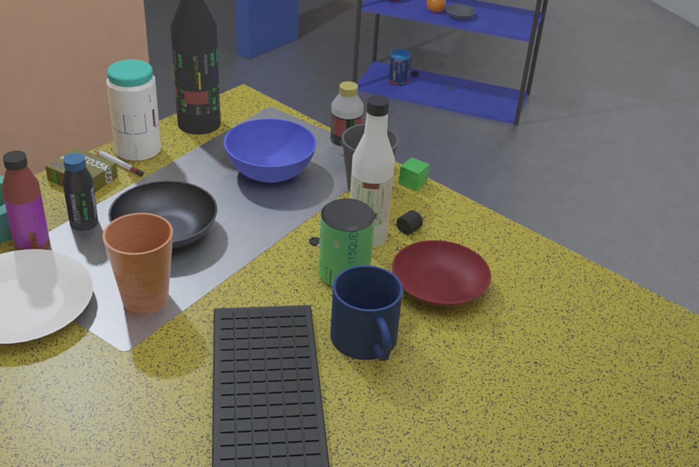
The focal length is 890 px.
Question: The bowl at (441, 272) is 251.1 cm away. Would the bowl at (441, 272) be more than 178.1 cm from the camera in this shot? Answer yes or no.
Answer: Yes

